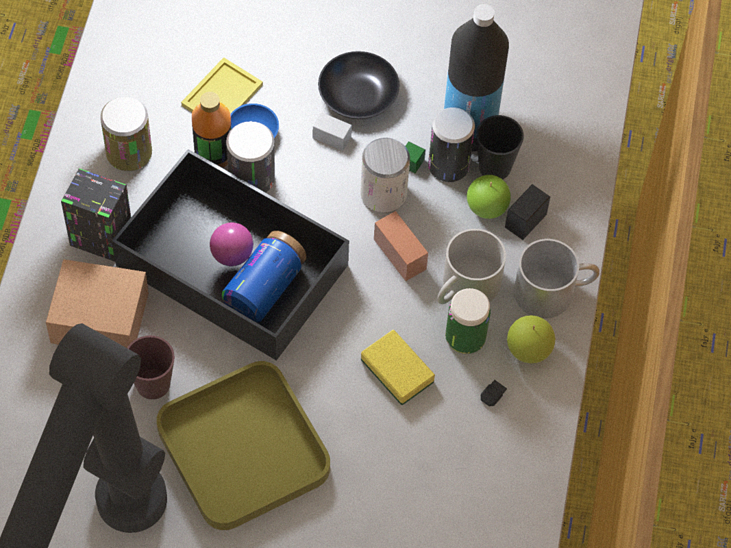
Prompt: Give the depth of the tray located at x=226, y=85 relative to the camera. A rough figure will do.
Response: 11 feet

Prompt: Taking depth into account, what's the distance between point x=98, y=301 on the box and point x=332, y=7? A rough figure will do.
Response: 2 feet

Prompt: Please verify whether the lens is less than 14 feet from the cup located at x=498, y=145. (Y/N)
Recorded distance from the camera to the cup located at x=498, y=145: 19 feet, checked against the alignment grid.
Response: N

